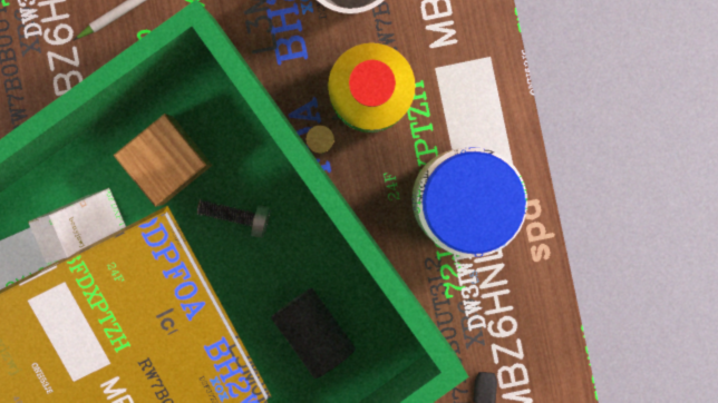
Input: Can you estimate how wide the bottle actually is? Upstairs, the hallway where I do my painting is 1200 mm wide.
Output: 57 mm.
